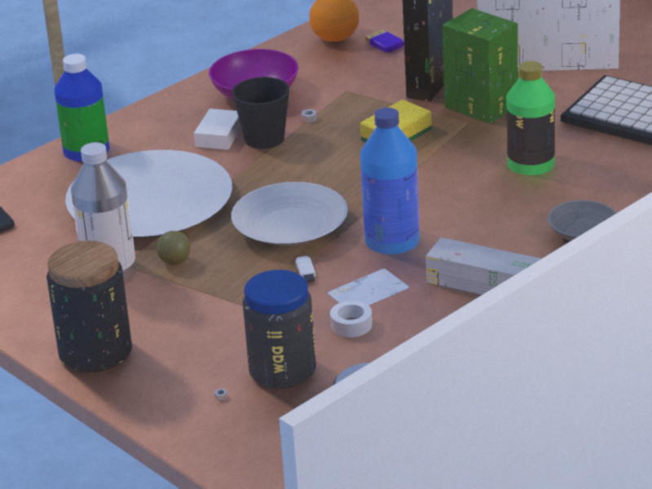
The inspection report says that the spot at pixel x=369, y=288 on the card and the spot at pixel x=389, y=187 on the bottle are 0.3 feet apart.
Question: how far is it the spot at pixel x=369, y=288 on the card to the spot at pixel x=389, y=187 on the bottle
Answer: 0.3 feet

